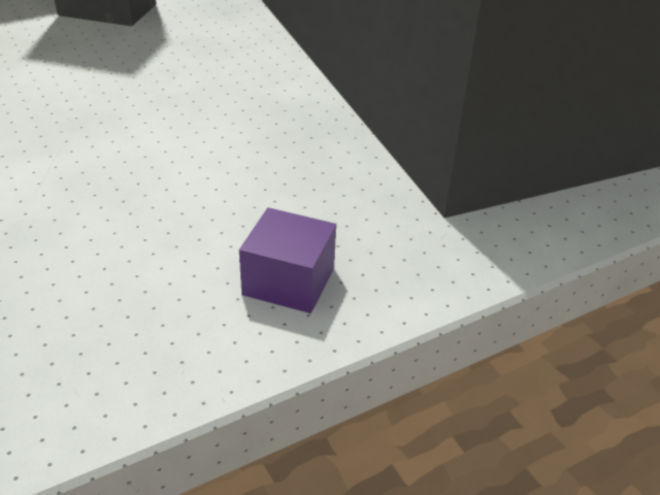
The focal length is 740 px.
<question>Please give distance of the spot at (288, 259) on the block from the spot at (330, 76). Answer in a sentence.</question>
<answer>From the spot at (288, 259) on the block to the spot at (330, 76) it is 6.9 in.</answer>
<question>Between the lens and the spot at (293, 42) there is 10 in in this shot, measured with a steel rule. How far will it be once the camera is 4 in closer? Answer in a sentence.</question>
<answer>That comes to 6 in.</answer>
